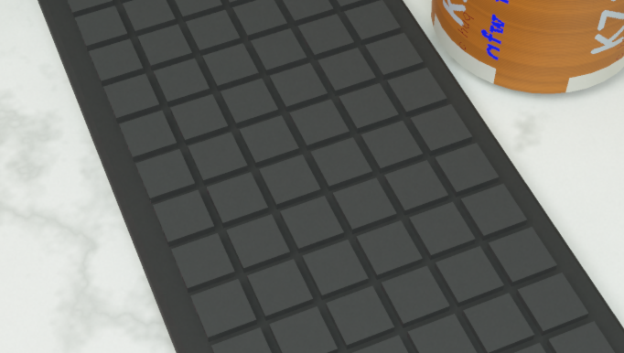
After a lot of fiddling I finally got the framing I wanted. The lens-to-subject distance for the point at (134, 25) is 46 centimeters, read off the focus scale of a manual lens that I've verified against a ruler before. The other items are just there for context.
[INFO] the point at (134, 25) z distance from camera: 46 centimeters
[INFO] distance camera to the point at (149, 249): 39.9 centimeters
